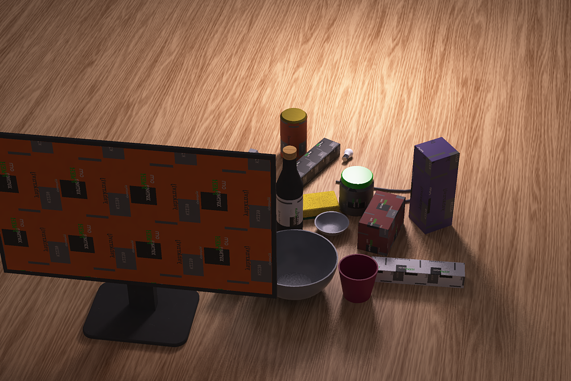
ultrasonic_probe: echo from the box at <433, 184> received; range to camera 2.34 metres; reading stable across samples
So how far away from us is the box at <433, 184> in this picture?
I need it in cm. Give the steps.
Distance from the camera: about 234.0 cm (your figure)
No estimate is needed, so the answer is 234.0 cm.
